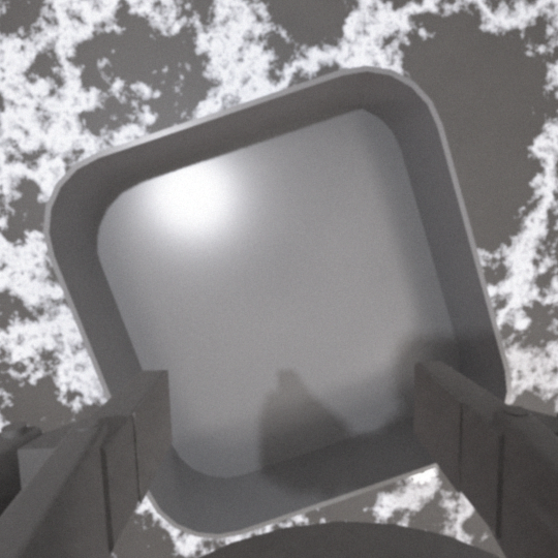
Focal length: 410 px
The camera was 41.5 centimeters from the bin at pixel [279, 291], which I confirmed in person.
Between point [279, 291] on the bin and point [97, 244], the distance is 18.7 centimeters.
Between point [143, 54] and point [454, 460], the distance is 42.1 centimeters.
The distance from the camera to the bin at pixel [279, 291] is 41.5 centimeters.
